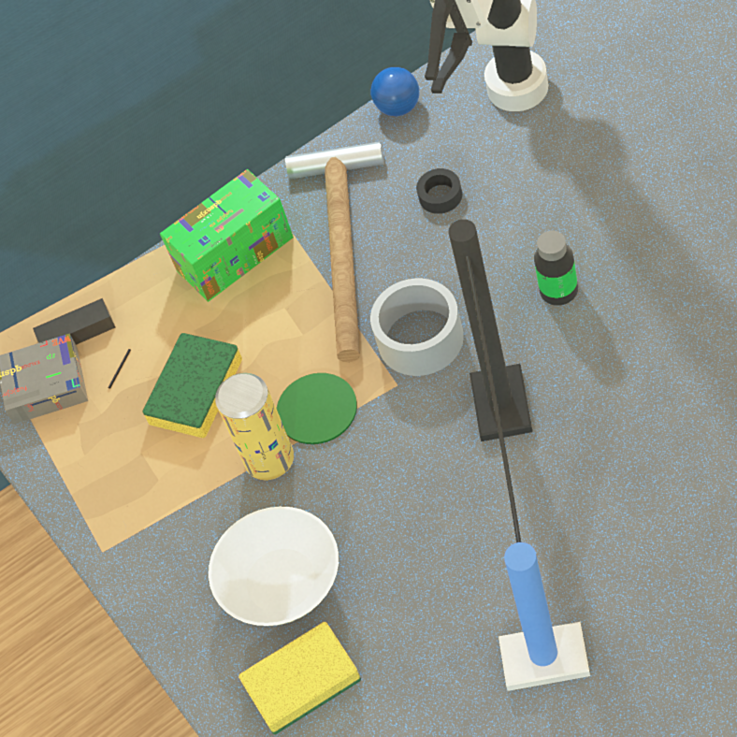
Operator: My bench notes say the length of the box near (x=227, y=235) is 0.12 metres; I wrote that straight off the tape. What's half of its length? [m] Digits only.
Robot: 0.06
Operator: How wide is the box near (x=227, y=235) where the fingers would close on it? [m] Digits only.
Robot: 0.08
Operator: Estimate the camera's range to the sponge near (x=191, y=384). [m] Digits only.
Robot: 1.78
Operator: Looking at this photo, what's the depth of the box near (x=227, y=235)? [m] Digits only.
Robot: 1.82
